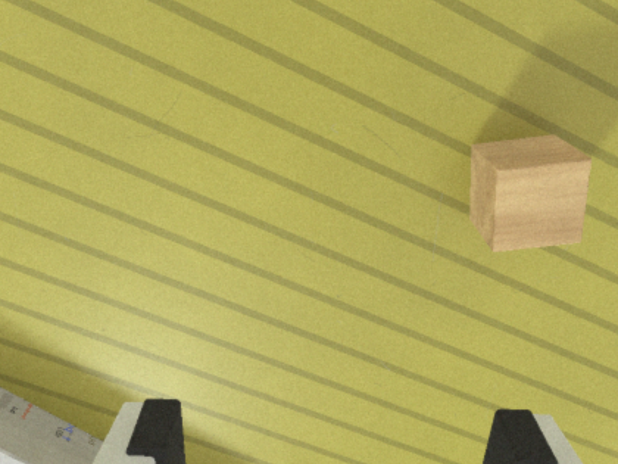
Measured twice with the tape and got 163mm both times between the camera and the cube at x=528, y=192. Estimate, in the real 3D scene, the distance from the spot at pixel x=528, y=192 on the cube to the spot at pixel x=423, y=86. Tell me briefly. I get 45mm.
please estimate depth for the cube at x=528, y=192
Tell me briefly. It's 163mm.
